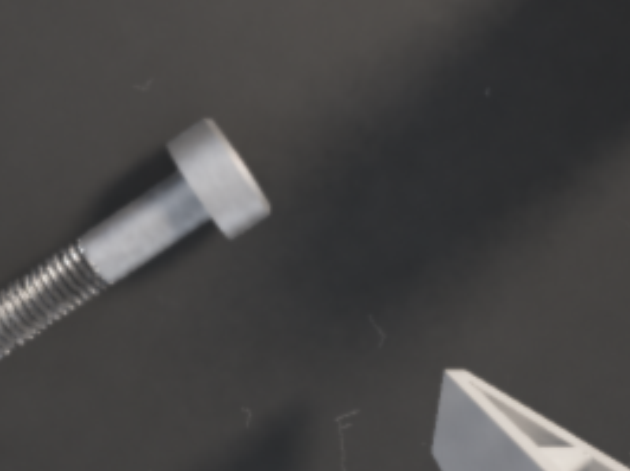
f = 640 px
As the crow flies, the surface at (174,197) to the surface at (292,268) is 33mm.
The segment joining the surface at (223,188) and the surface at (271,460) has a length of 68mm.
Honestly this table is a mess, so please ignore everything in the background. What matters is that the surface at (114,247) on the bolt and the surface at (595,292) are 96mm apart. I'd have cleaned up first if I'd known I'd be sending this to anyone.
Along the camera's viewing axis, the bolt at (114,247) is 98mm out.
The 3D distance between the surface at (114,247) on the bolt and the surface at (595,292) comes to 96mm.
